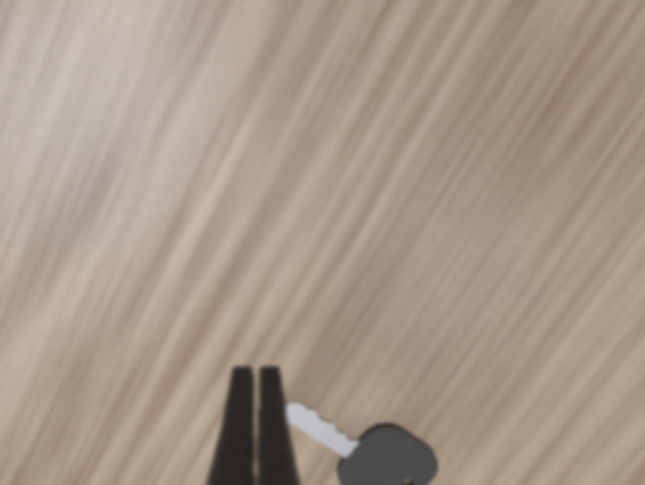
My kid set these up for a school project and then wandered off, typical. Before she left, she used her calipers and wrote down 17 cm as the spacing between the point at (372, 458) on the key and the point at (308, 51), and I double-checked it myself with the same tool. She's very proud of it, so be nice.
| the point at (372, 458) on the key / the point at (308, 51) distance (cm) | 17 |
